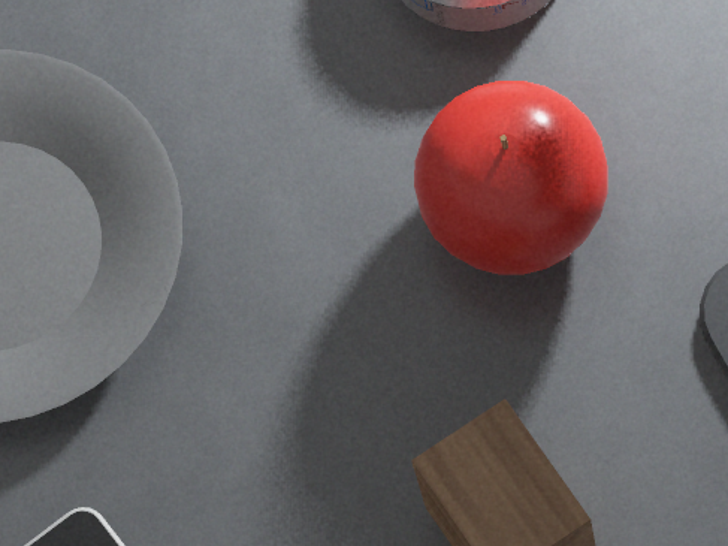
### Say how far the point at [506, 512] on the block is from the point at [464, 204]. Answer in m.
0.13 metres

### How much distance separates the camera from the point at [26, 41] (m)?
2.09 metres

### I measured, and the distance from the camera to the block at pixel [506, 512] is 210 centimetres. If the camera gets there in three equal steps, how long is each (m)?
0.7 metres

